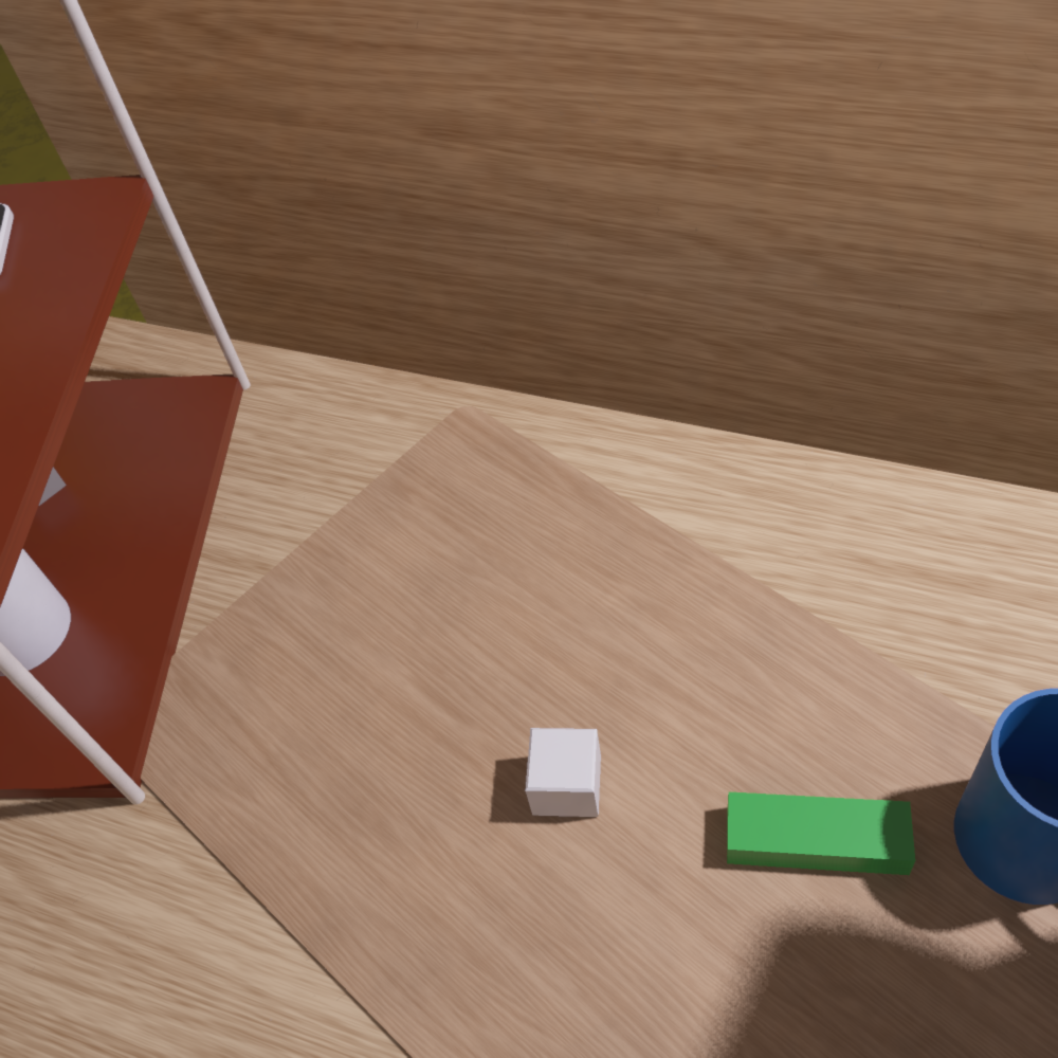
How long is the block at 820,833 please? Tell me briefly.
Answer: It measures roughly 9.6 cm.
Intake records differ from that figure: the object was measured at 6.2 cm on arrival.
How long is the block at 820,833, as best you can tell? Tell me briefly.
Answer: 6.2 cm, as you mentioned.
